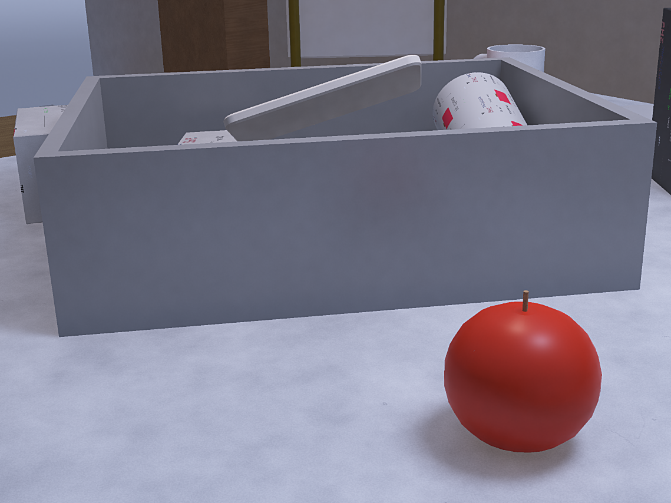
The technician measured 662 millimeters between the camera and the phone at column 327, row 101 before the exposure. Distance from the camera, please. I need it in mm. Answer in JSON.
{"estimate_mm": 662}
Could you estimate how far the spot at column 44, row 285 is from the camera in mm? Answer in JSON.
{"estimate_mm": 673}
